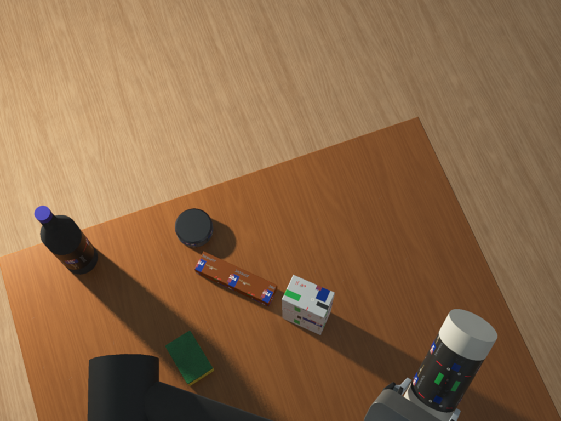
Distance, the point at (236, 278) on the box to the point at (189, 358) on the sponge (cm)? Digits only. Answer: 19.9
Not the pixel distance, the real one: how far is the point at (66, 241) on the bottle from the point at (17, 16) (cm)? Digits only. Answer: 184.5
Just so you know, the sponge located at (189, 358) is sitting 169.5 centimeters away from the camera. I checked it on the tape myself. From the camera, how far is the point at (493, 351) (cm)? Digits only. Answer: 172.9
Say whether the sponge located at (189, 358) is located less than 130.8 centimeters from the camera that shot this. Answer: No.
